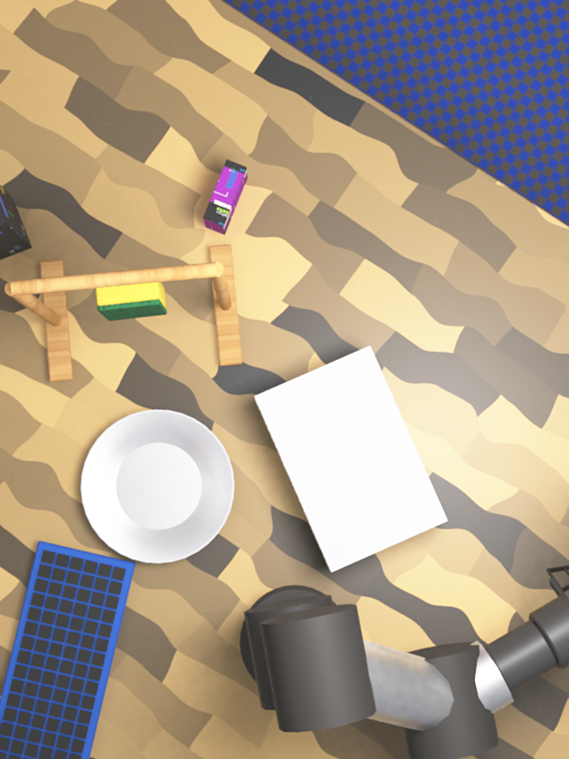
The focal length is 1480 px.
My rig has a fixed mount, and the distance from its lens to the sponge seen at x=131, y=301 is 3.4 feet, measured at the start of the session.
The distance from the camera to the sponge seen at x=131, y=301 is 3.4 feet.
